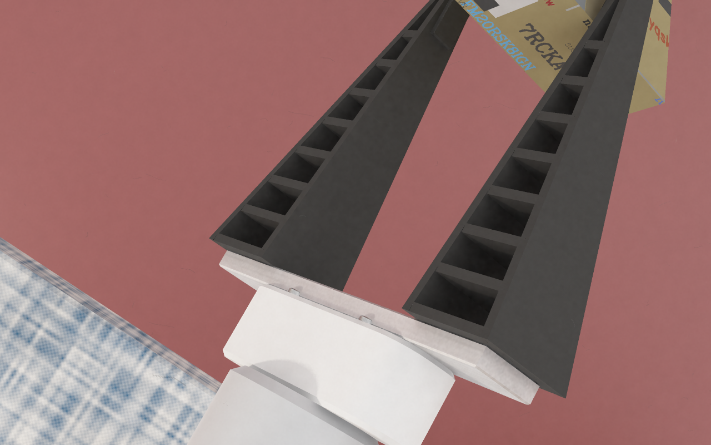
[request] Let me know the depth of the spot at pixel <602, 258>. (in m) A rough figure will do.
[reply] 1.17
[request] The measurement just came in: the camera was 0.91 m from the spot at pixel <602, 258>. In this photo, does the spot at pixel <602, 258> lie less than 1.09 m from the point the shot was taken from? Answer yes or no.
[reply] yes
